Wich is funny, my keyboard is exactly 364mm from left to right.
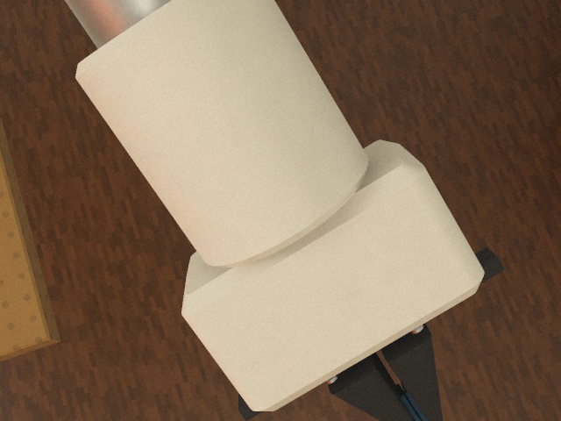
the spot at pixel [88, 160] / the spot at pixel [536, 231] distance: 850mm
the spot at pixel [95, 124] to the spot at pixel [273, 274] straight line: 1259mm
